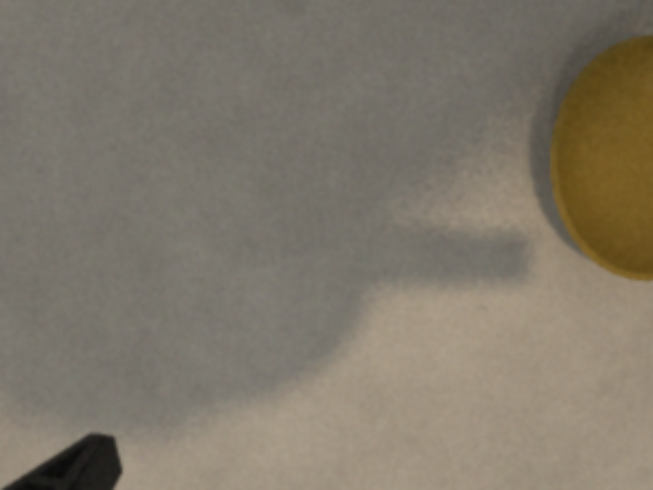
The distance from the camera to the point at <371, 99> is 22.7 centimeters.
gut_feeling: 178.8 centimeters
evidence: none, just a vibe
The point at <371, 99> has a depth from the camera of 22.7 centimeters.
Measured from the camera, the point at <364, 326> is 25 centimeters away.
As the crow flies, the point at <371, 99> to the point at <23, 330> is 19.8 centimeters.
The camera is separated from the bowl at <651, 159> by 22.5 centimeters.
